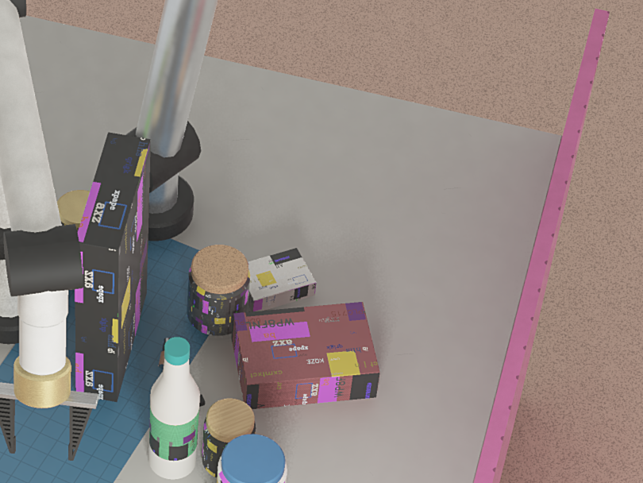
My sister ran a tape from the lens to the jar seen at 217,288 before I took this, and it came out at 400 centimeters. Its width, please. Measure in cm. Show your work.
Depth = 400.0 cm (given)
Edge pixels: (188, 288), (248, 291)
Span in pixels = sqrt((248 - 188)^2 + (291 - 288)^2) = 60 px
Focal length ≈ 2340 px
Real span = depth * span in pixels / focal length = 400.0 * 60 / 2340 = 10.3 cm
